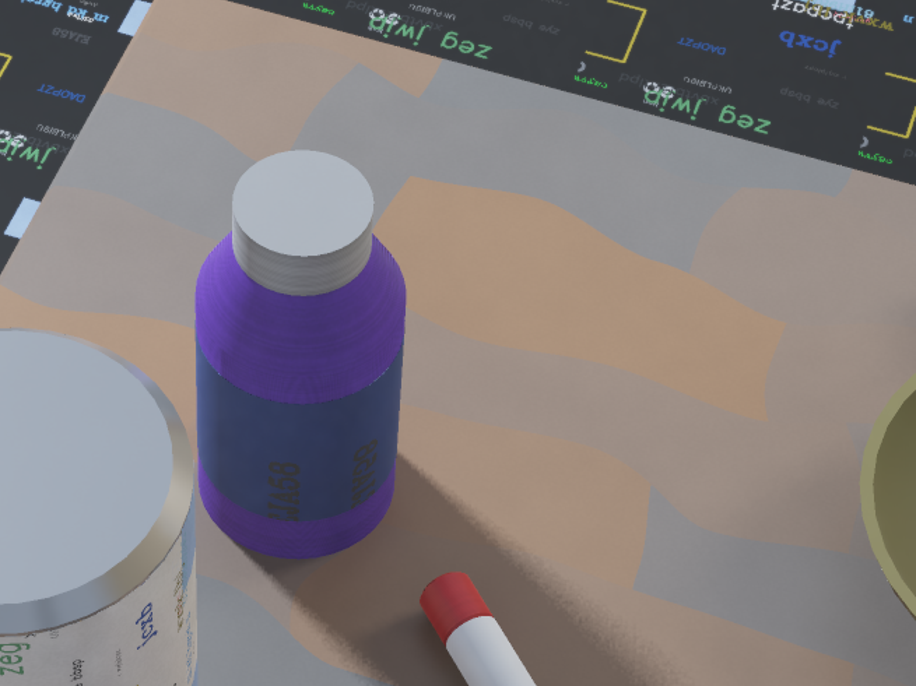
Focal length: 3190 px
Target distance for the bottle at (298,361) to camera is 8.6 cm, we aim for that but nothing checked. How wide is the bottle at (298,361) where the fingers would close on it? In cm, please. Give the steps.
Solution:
Distance ≈ 69.8 cm
Edges: (196, 354), (402, 354)
Span in pixels = 402 - 196 = 206 px
Actual span = distance × span in pixels / focal length = 69.8 × 206 / 3190 = 4.5 cm
